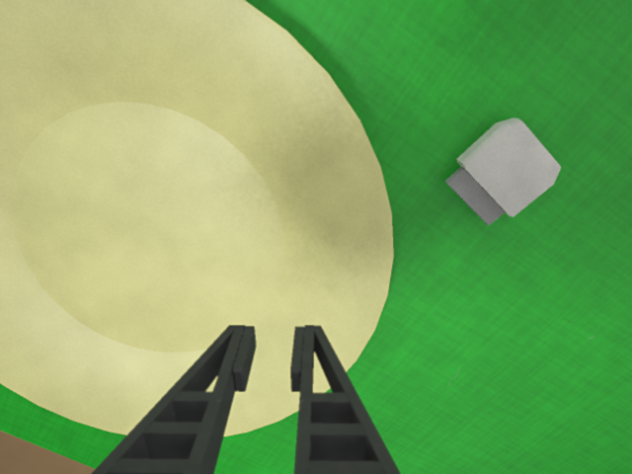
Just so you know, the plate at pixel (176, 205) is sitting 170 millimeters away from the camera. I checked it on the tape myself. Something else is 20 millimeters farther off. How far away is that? 190 millimeters
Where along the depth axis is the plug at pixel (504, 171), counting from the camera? 154 millimeters
